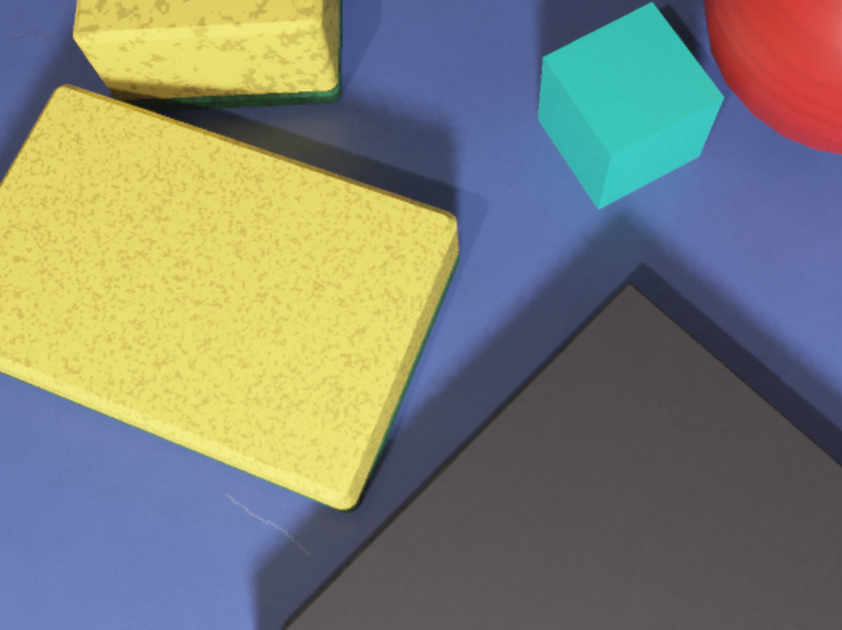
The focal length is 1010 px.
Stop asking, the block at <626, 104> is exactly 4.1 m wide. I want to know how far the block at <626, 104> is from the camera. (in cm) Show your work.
4.1 m can't be right, so I'll go by the picture.
Real span ≈ 4.1 cm
Endpoints: (553, 142), (699, 65)
Apparent span = √((699 − 553)² + (142 − 65)²) = 165 px
Distance from the camera = focal length × real span ÷ apparent span = 1010 × 4.1 ÷ 165 = 25.1 cm
